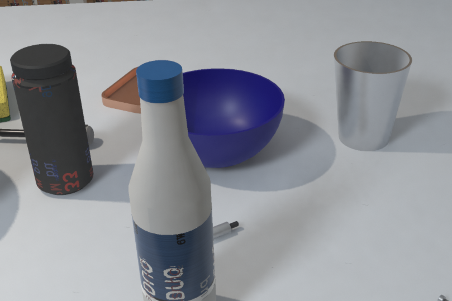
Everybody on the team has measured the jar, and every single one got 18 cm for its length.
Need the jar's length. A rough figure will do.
18 cm.
